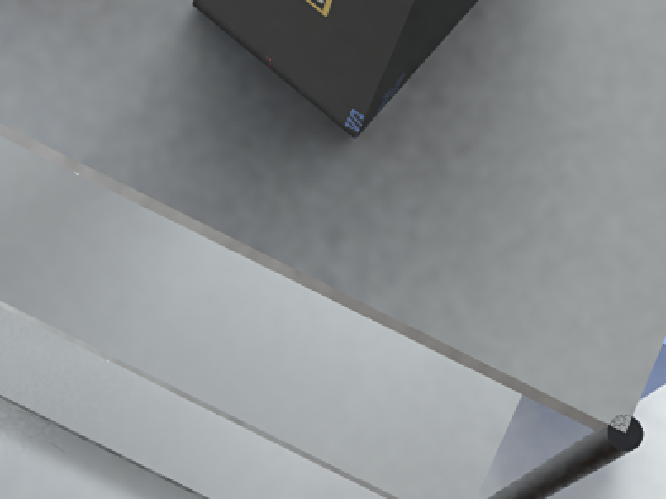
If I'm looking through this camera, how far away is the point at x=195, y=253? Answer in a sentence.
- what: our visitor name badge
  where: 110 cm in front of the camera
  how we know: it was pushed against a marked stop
I'd say 81.5 cm.
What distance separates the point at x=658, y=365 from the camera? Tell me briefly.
About 99.9 cm.
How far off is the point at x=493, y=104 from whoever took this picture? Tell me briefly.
Estimated at 57.1 cm.
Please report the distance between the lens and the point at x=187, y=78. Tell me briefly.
Around 56.1 cm.
